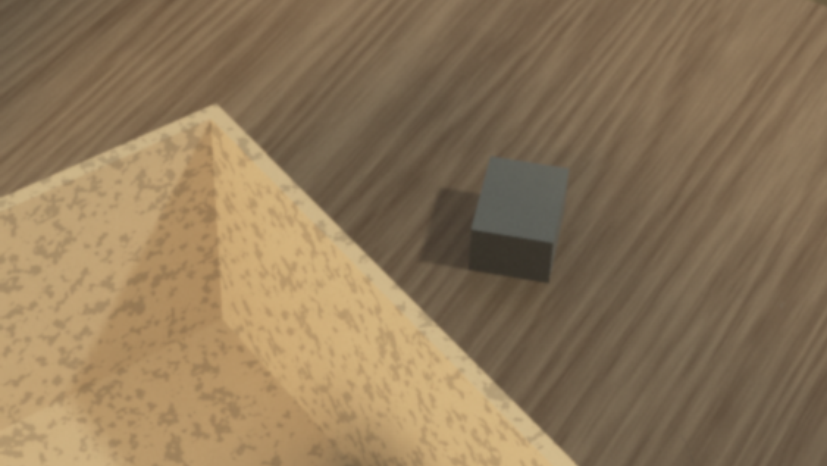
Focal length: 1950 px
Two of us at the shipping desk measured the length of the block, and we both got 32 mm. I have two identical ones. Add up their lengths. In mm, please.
64
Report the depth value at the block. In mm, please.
506
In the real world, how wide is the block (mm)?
22
